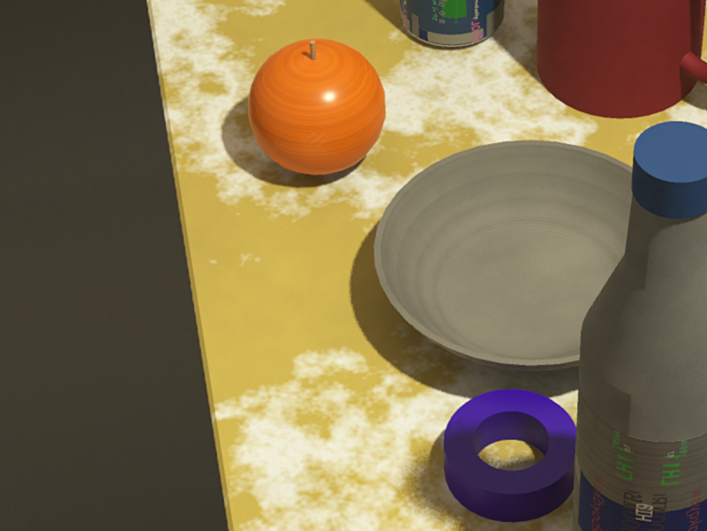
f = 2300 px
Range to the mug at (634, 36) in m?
1.082
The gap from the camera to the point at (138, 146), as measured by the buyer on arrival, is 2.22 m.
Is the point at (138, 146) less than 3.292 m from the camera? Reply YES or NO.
YES
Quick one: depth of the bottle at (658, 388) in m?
0.812
